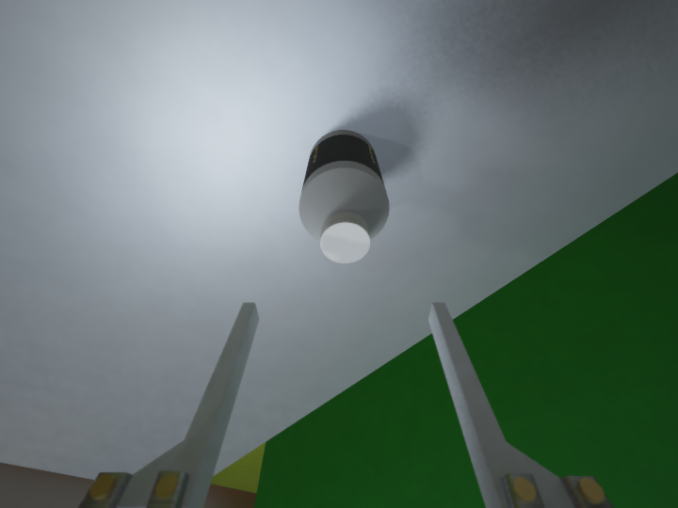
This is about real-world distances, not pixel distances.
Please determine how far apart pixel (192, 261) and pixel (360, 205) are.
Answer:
Approximately 25.4 cm.
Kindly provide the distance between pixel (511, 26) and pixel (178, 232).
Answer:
Approximately 35.4 cm.
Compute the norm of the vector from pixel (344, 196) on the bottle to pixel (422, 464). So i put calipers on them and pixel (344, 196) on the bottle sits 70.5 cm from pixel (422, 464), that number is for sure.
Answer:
70.5 cm.
